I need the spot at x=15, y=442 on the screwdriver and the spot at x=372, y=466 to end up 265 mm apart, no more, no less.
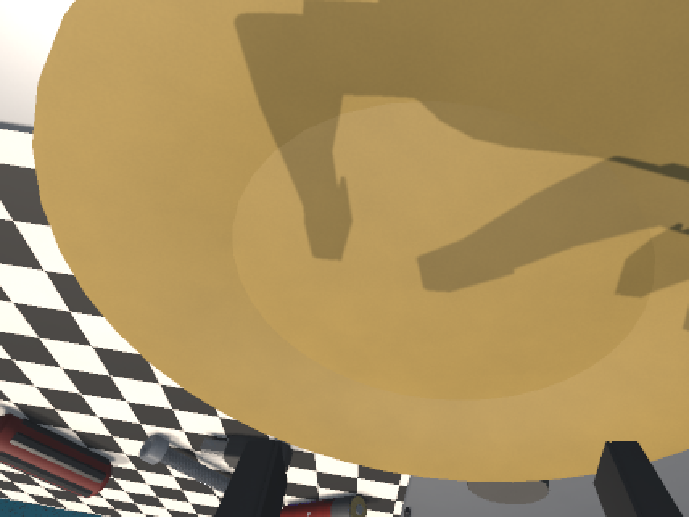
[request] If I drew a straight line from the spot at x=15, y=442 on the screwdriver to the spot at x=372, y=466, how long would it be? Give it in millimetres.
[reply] 218 mm
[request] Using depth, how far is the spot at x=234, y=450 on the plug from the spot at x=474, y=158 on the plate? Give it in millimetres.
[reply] 226 mm
